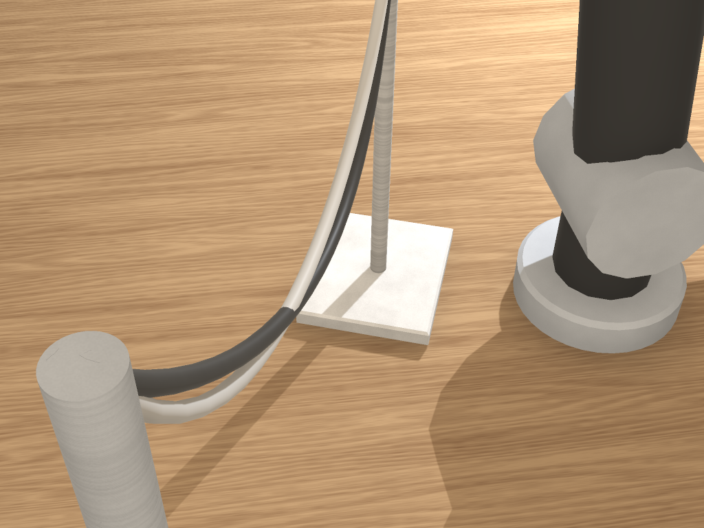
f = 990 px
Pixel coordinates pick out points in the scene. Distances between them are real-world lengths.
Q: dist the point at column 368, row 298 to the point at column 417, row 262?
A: Roughly 2.3 inches
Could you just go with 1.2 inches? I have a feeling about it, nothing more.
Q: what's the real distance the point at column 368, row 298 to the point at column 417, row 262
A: Roughly 2.3 inches
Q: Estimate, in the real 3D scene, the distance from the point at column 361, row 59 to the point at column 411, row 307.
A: Roughly 15.3 inches
